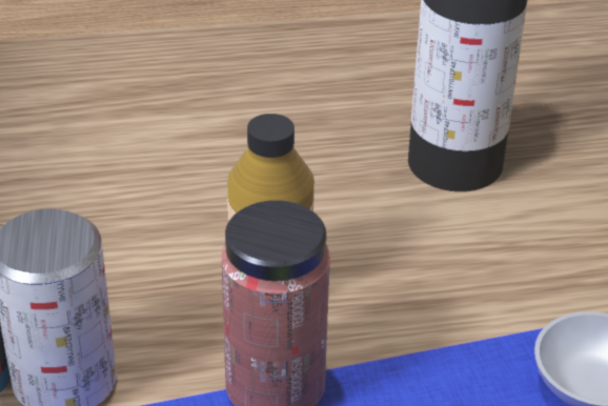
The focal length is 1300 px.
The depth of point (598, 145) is 1.055 m.
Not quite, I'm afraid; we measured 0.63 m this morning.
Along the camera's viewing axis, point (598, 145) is 0.63 m out.
